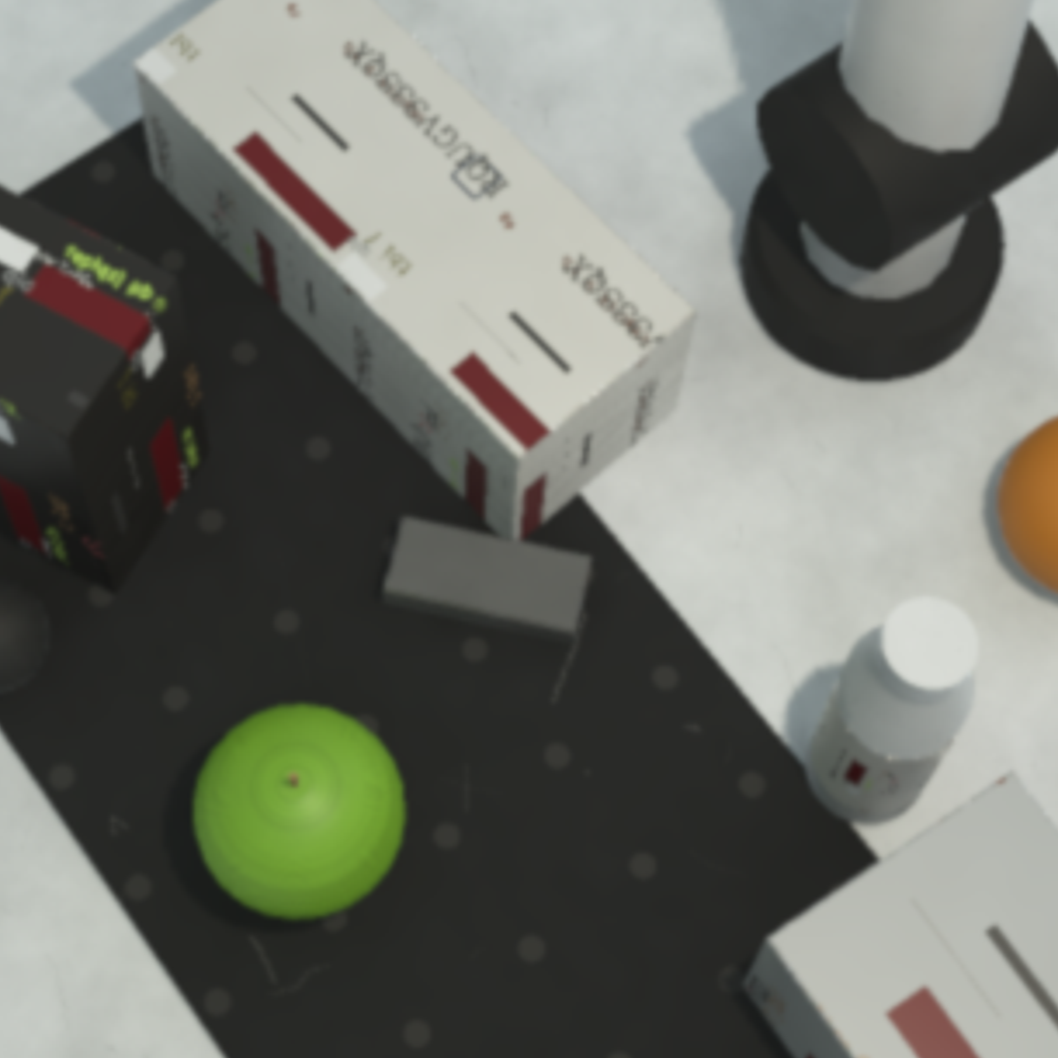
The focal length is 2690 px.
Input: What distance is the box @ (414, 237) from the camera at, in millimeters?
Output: 962
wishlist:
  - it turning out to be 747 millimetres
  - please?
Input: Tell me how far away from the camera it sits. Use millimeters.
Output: 962
